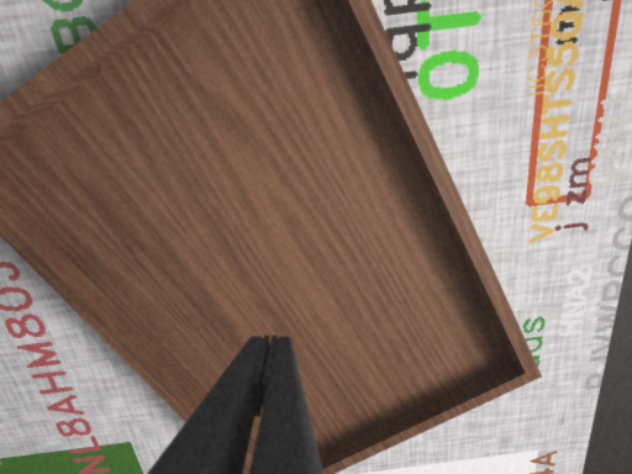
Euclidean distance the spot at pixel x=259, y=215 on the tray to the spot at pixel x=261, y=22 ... 76 mm.
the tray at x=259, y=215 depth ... 150 mm.
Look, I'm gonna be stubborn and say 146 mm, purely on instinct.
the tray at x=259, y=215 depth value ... 150 mm.
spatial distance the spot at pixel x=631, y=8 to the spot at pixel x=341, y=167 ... 132 mm.
